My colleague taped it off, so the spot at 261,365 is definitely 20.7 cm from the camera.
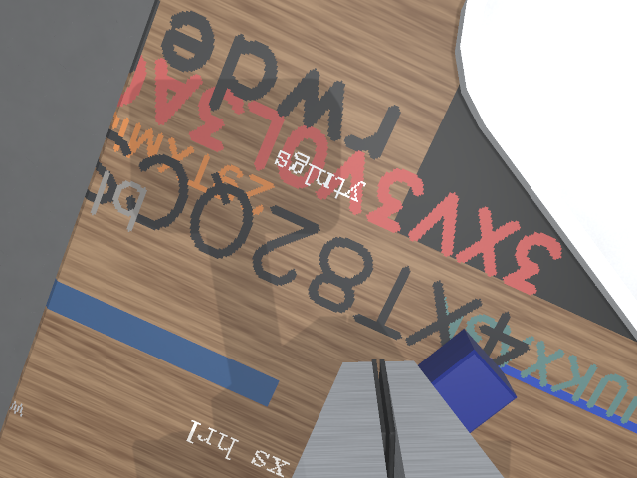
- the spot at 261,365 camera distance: 20.7 cm
